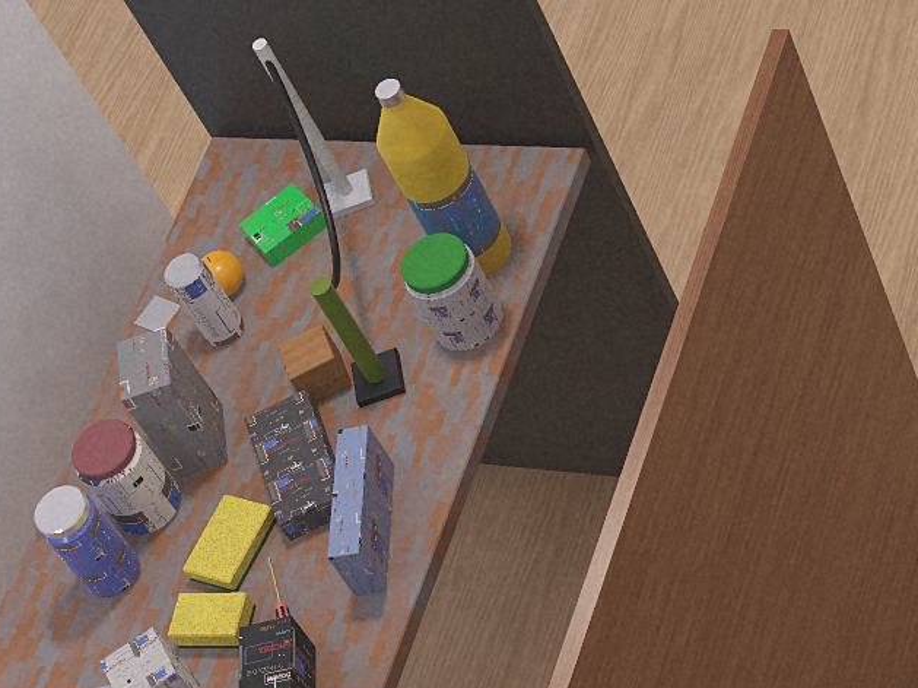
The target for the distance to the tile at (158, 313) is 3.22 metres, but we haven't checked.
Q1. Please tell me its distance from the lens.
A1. 3.42 metres

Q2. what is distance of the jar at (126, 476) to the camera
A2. 3.13 metres

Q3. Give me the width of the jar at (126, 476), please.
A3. 0.08 metres

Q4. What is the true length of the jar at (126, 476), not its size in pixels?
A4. 0.15 metres

